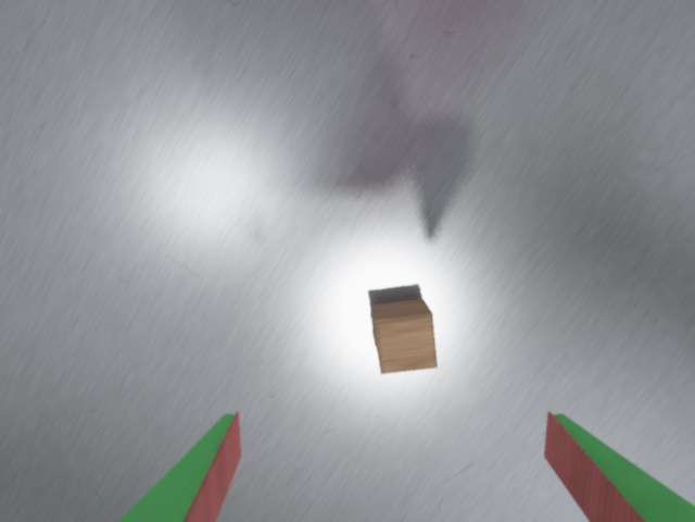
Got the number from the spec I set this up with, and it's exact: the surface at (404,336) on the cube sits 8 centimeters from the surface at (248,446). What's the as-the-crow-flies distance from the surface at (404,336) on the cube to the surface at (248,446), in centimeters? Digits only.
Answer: 8
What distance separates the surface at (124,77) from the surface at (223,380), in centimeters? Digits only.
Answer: 11.1
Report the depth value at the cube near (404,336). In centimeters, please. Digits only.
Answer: 14.4
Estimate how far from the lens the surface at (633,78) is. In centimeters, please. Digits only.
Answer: 14.8
